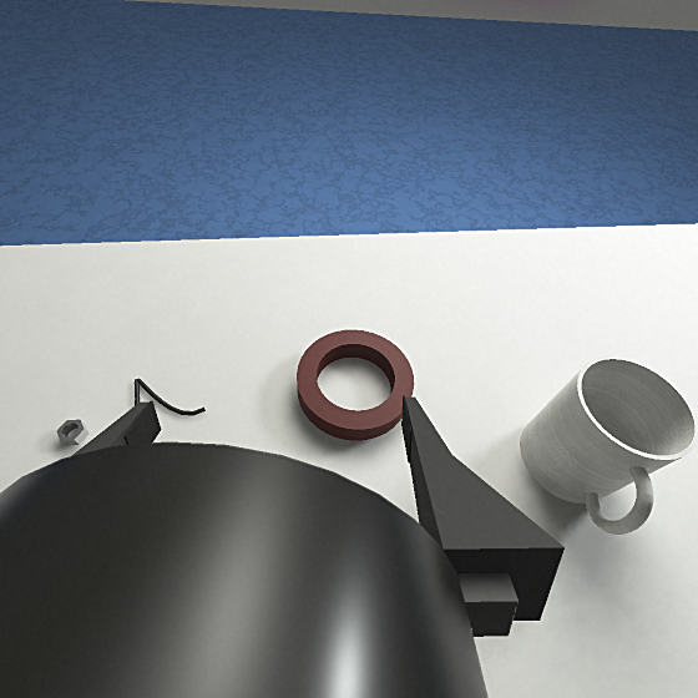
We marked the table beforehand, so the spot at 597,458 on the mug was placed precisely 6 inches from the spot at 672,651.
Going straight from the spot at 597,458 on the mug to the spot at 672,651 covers 6 inches.
